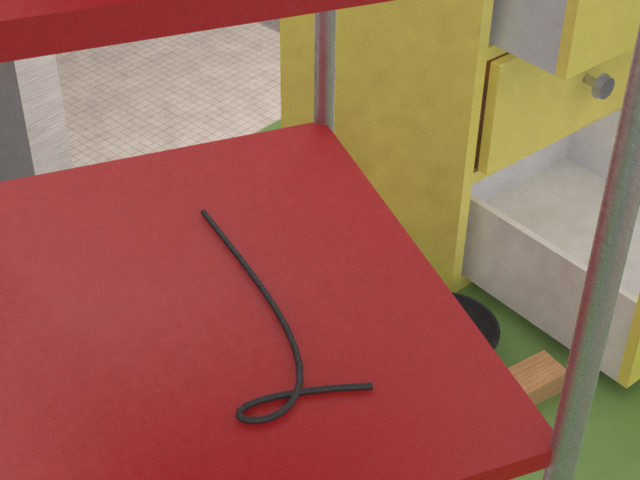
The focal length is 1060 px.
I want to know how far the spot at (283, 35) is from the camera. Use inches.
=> 48 inches
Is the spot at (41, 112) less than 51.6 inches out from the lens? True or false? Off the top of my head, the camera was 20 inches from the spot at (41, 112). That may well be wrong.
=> false
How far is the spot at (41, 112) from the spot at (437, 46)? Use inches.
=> 52.7 inches
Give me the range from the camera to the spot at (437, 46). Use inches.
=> 40.2 inches
